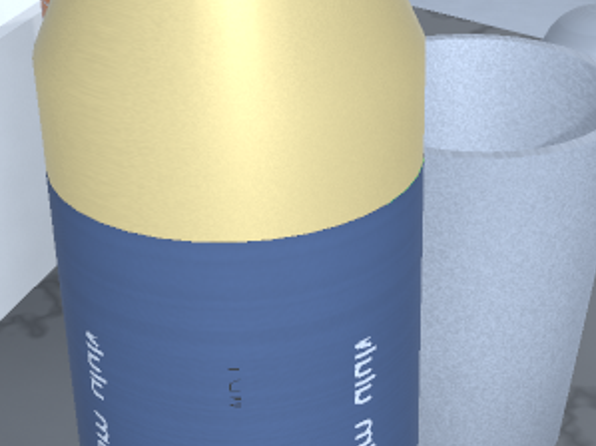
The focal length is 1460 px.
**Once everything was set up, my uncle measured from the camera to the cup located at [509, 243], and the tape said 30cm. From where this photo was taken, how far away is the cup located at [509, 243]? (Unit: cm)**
30 cm

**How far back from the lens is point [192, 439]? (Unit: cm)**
22.8 cm

